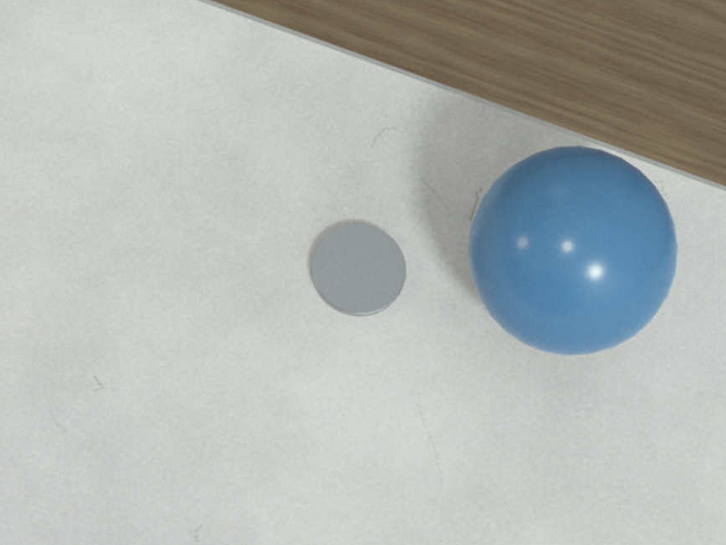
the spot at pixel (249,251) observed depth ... 54.5 centimetres.
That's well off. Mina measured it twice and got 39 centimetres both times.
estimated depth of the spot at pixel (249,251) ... 39 centimetres.
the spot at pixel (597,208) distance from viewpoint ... 36.5 centimetres.
